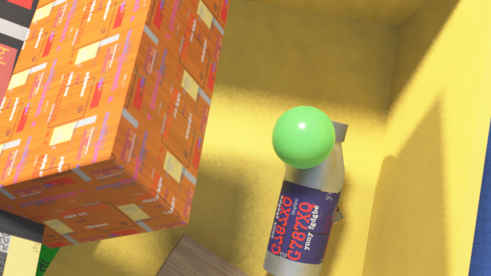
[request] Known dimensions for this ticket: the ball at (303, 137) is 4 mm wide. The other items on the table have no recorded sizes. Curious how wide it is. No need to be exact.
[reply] 4 mm can't be right. It looks like about 4 centimeters.
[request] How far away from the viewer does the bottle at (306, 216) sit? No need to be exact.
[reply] 51 centimeters
